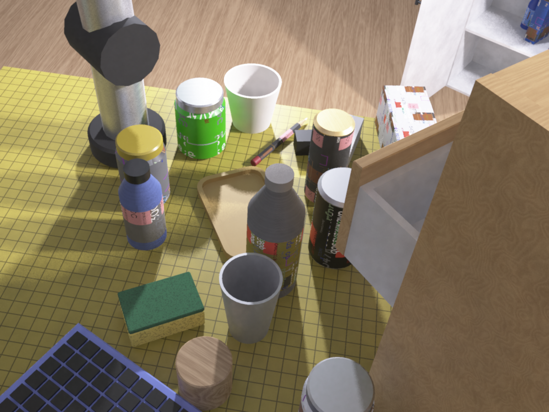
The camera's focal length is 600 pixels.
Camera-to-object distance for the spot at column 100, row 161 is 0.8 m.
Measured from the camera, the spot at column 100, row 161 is 0.8 m away.
